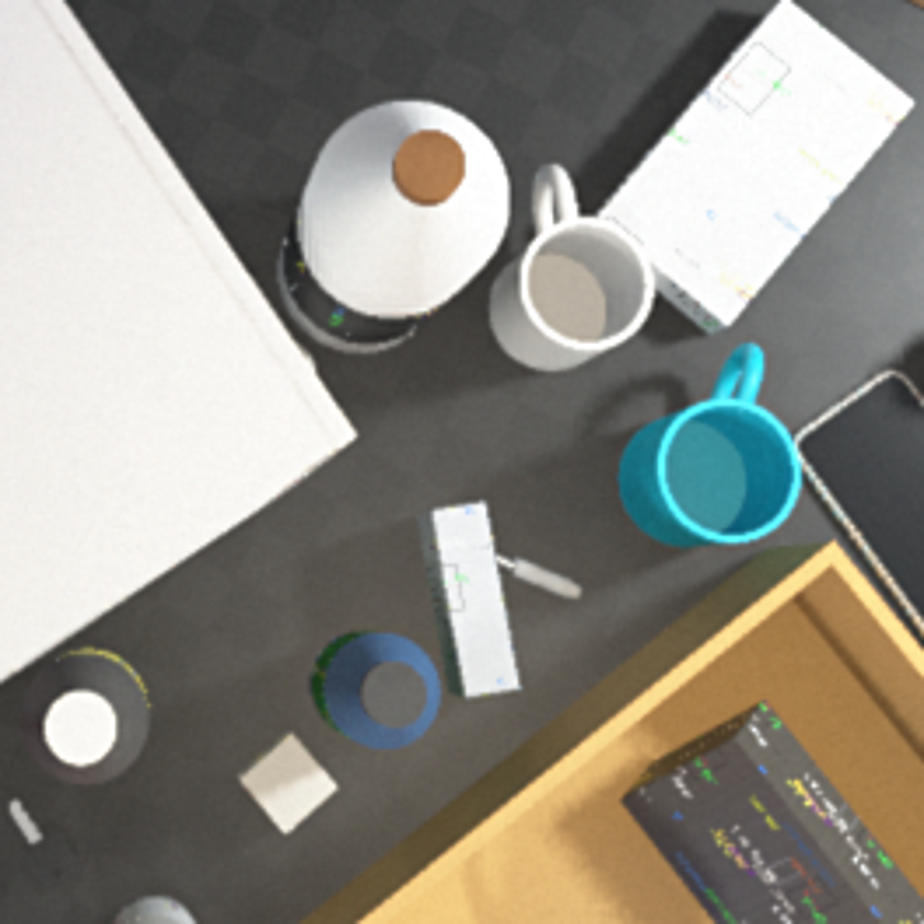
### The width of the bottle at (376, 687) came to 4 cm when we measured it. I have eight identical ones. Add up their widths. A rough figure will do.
32 cm

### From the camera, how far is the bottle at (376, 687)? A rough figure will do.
around 82 cm

